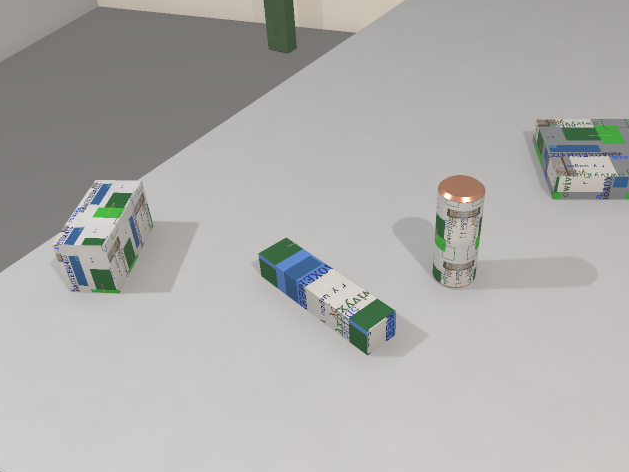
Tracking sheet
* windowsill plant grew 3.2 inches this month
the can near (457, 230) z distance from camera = 30.2 inches
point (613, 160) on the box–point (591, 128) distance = 3.7 inches
